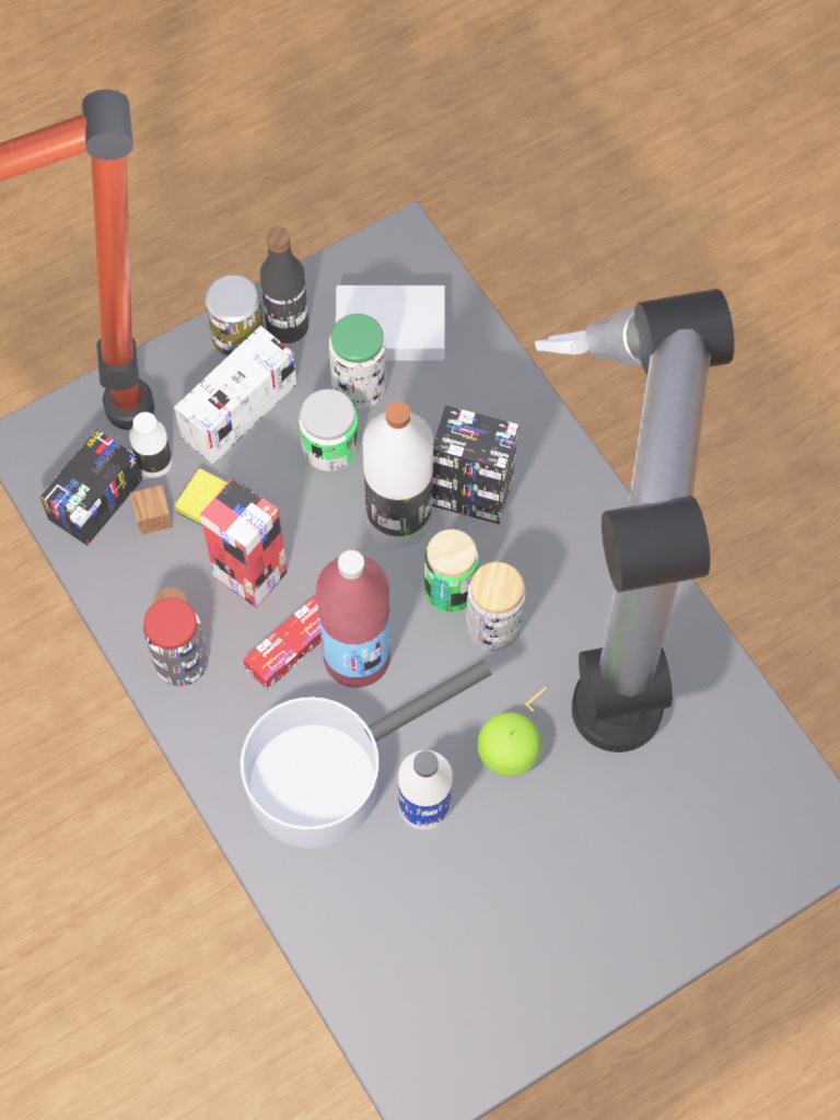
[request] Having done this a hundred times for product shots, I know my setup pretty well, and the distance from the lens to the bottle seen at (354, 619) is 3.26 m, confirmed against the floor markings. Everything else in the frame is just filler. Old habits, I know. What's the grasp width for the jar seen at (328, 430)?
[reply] The physical width of the jar seen at (328, 430) comes out to 0.1 m.
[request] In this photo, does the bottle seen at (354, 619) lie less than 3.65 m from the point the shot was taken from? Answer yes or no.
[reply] Yes.
